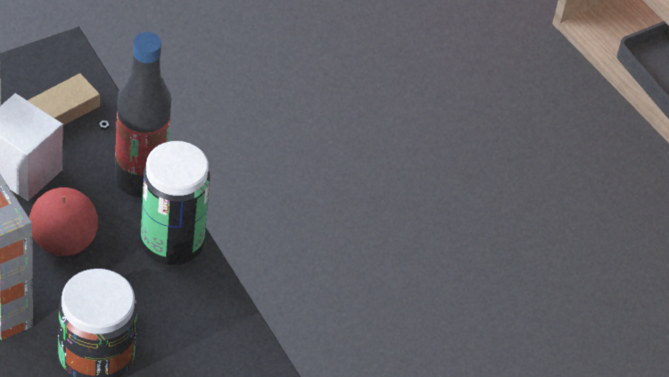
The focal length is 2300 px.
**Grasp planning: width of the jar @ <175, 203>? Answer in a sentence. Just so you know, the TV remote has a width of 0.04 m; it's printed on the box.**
The jar @ <175, 203> measures 0.07 m across.

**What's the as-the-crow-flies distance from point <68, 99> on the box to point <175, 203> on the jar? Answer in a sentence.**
Measured in 3D, the distance from point <68, 99> on the box to point <175, 203> on the jar is 0.27 m.

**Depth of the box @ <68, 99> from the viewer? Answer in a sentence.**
The box @ <68, 99> is at a depth of 2.7 m.

